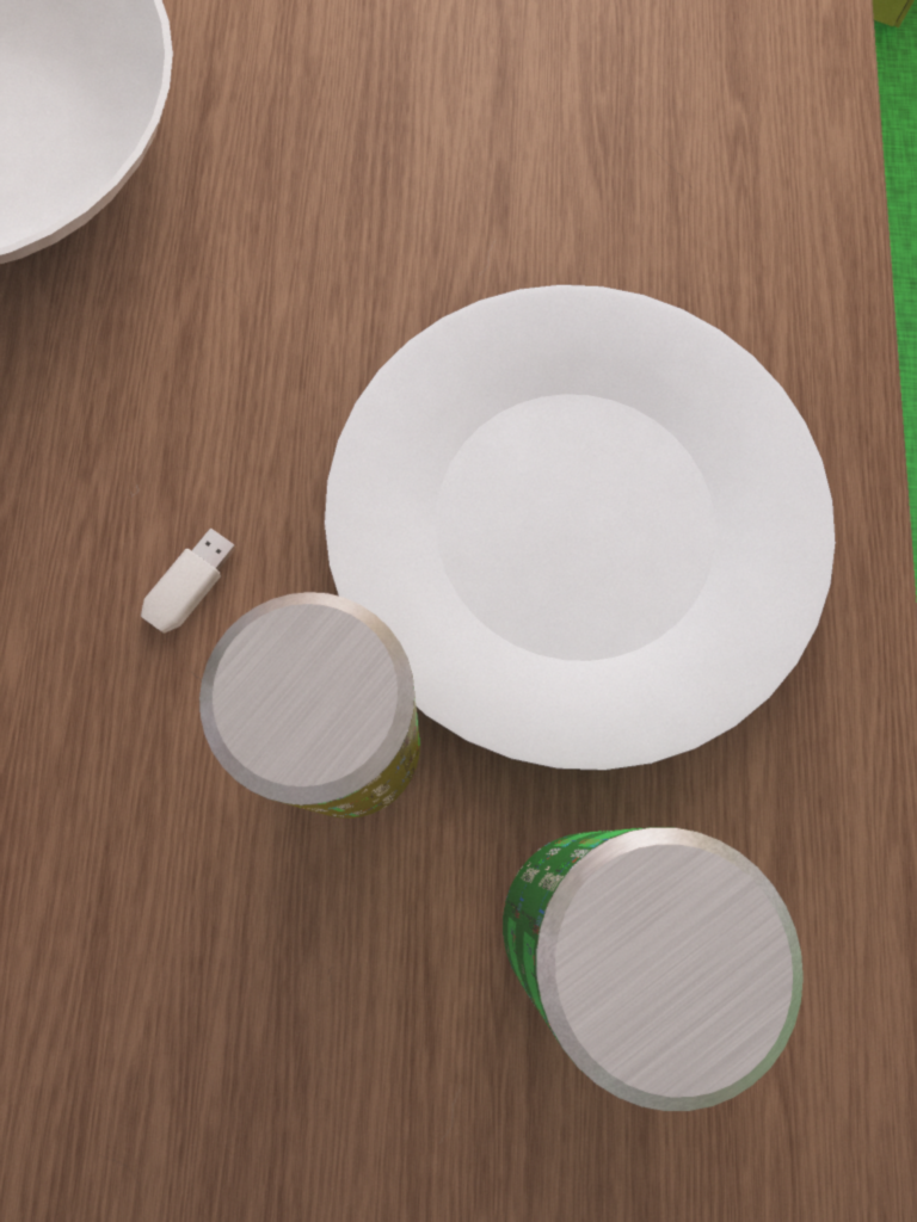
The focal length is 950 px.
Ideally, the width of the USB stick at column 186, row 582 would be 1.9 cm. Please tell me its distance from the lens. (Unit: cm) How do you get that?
Physical span ~ 1.7 cm
Opposite edges: (170, 566), (204, 594)
Apparent span = sqrt((204 - 170)**2 + (594 - 566)**2) = 44 px
Depth = focal length * physical span / apparent span = 950 * 1.7 / 44 = 36.7 cm
